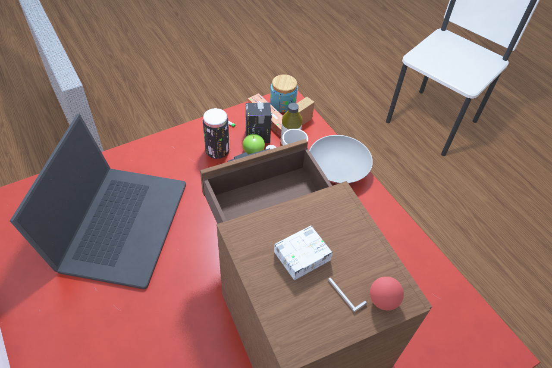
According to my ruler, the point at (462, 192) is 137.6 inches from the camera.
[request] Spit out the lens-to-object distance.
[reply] 137.6 inches
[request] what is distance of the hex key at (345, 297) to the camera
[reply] 46.2 inches
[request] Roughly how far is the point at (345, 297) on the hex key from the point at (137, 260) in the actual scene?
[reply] 30.6 inches
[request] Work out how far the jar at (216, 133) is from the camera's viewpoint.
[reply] 72.6 inches
